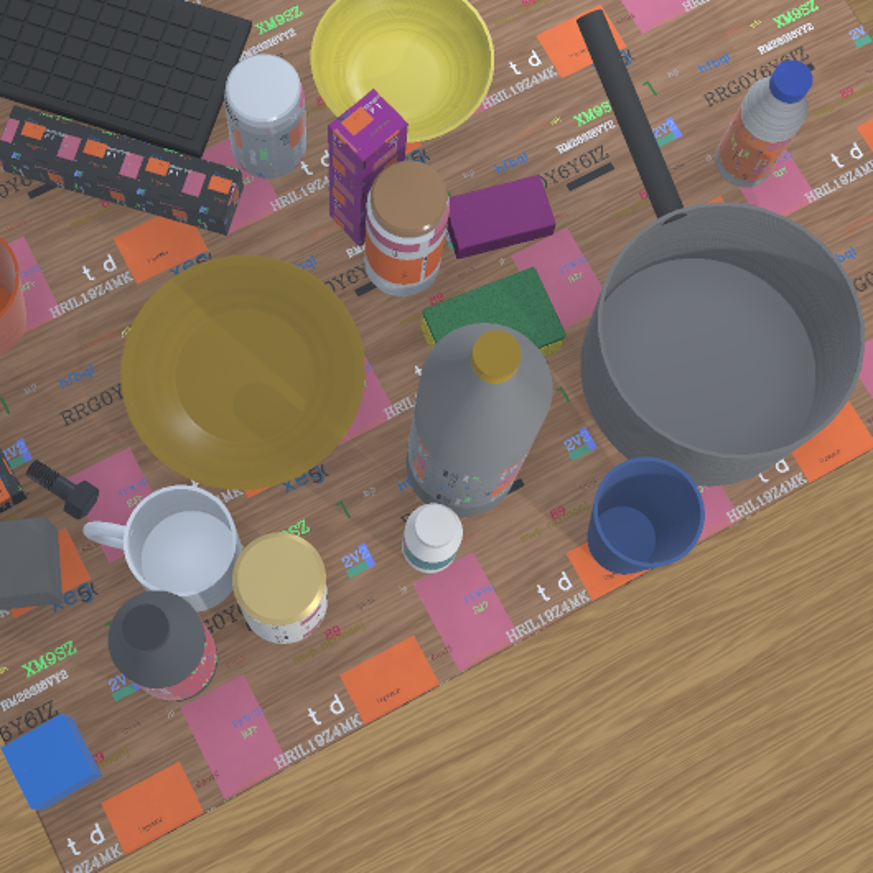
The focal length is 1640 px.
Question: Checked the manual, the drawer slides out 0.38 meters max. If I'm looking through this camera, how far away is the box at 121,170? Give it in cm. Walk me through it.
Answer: Real span ≈ 5.3 cm
Endpoints: (110, 201), (128, 138)
Apparent span = √((128 - 110)² + (201 - 138)²) = 66 px
Distance from the camera = focal length × real span / apparent span = 1640 × 5.3 / 66 = 131.7 cm
